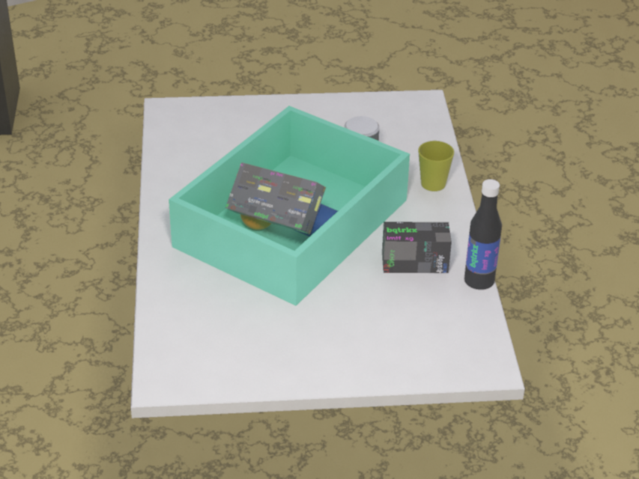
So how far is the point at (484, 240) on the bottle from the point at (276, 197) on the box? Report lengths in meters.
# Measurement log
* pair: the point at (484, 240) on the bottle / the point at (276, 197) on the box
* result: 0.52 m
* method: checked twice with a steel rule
0.52 m
